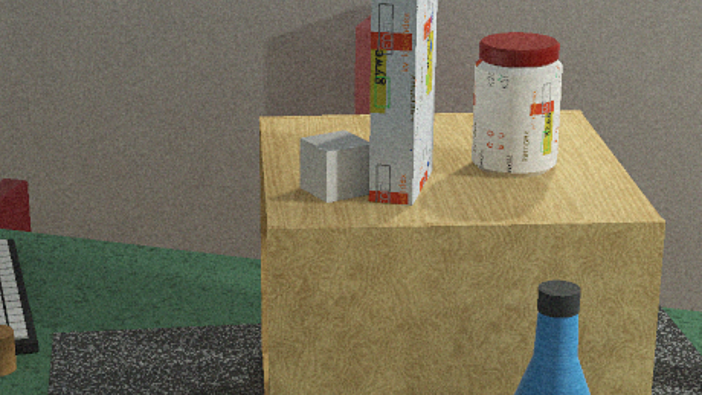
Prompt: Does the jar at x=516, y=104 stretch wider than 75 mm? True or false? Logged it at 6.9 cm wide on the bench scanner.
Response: false

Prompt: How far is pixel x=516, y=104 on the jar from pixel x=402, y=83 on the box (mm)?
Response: 119

